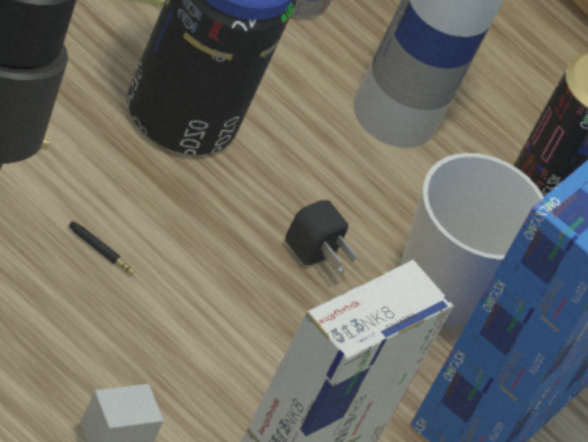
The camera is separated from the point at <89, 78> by 8 ft.
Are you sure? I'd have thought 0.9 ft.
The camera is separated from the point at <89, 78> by 8 ft.
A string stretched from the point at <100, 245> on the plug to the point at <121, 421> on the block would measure 0.5 ft.
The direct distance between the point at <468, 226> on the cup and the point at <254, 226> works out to 0.5 ft.
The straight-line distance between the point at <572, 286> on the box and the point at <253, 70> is 1 ft.
